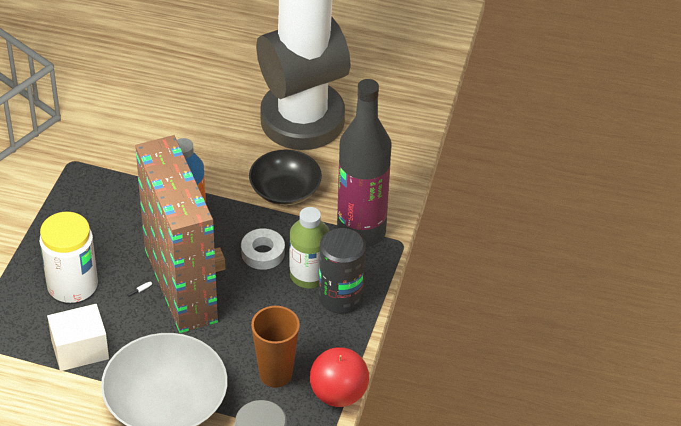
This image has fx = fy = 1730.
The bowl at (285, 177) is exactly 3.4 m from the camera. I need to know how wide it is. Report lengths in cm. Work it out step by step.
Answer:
Depth = 340.0 cm (as stated)
Edge pixels: (249, 177), (321, 177)
Apparent span = 321 − 249 = 72 px
Real span = depth × apparent span ÷ focal length = 340.0 × 72 ÷ 1730 = 14.2 cm
